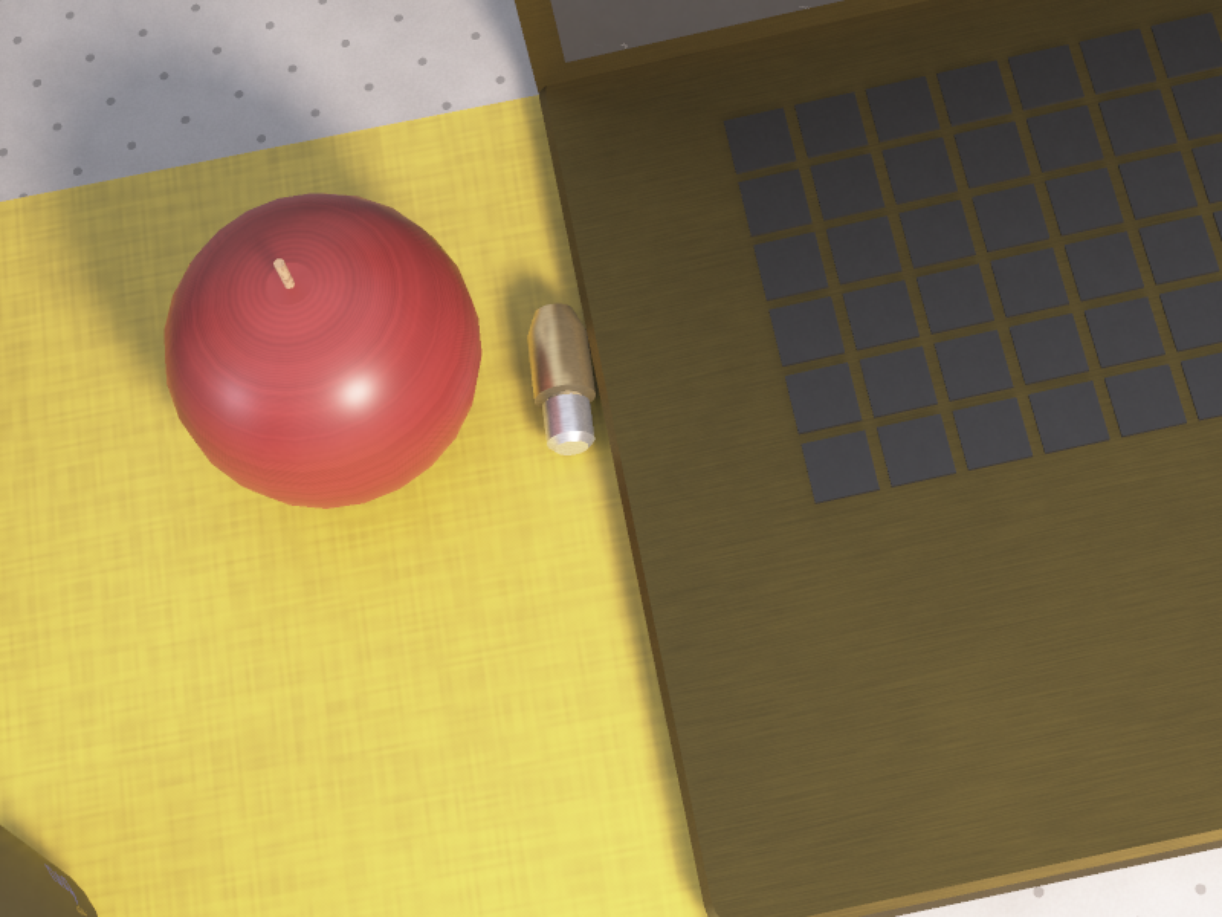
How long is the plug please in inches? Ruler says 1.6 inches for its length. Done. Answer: 1.6 inches end to end.
